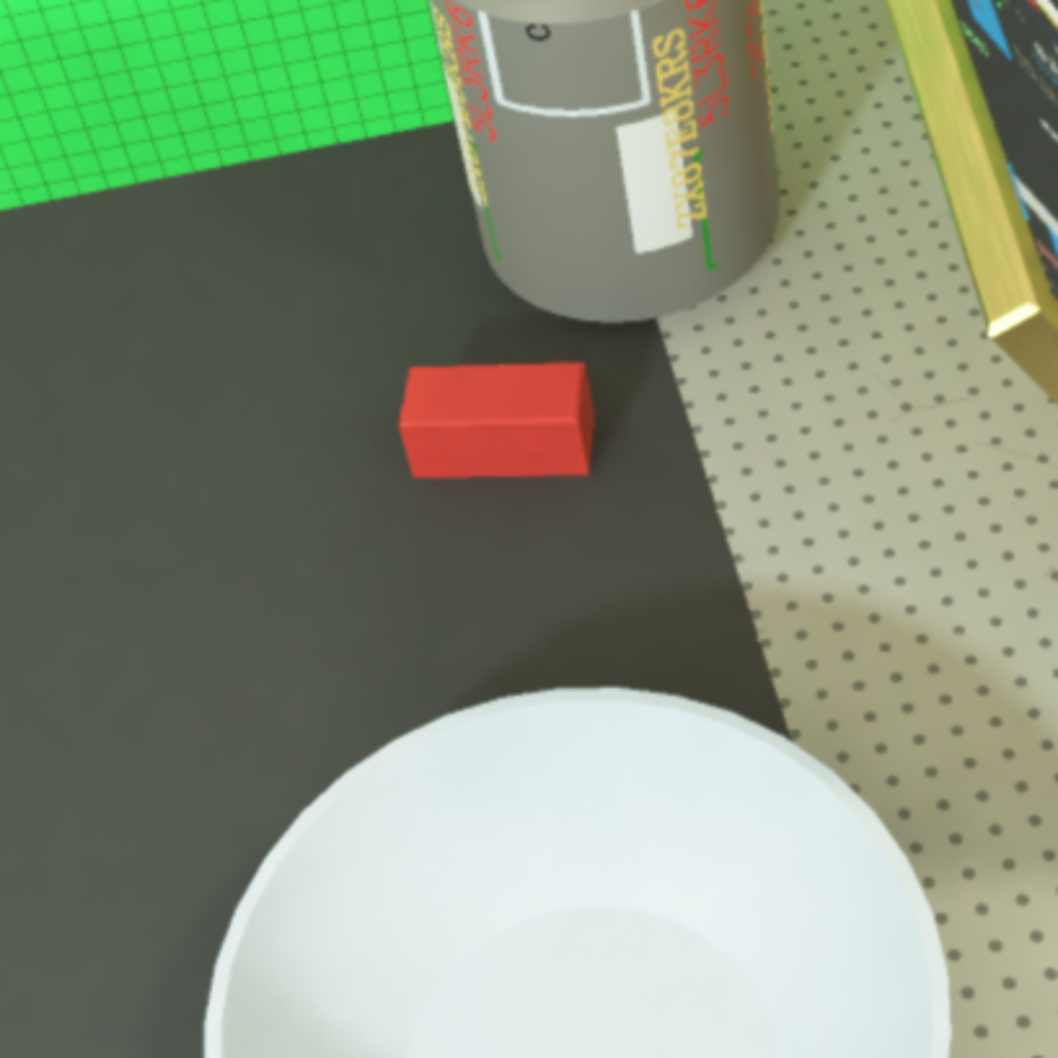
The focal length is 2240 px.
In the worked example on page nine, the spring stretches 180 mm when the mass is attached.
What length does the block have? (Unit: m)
Roughly 0.047 m.
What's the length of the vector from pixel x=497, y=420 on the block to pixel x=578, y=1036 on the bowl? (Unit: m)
Around 0.155 m.
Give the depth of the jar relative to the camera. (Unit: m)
Estimated at 0.516 m.
